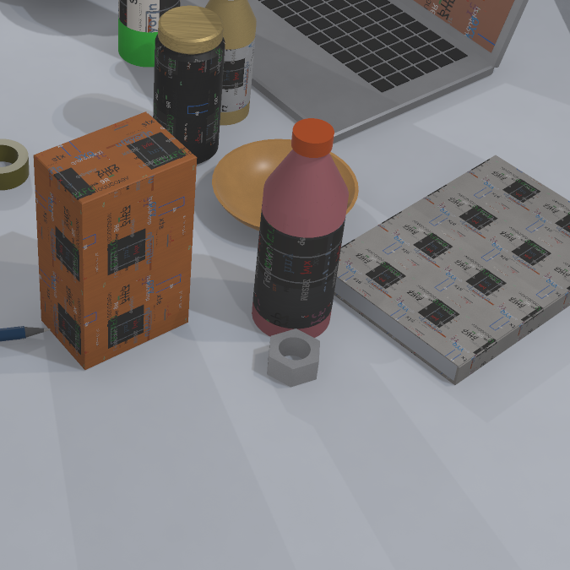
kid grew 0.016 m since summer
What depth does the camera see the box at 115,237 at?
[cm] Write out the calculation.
Real size ≈ 11.6 cm
Opposite edges: (38, 244), (192, 237)
Size in the image = √((192 - 38)² + (244 - 237)²) = 154 px
Focal length ≈ 1440 px
Distance from the camera = focal length · real size / size in the image = 1440 · 11.6 / 154 = 108.5 cm
